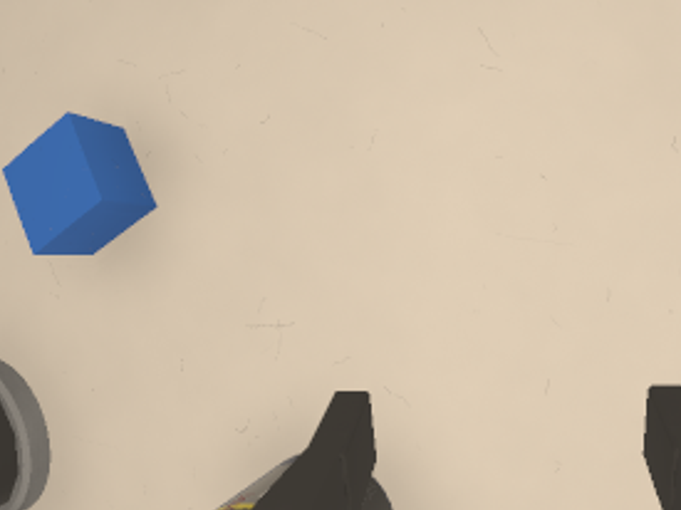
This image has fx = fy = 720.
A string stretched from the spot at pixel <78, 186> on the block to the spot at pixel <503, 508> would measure 23 centimeters.
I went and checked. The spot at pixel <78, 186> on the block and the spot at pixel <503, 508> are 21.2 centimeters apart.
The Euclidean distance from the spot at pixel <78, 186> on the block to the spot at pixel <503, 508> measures 21.2 centimeters.
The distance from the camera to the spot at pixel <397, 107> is 28 centimeters.
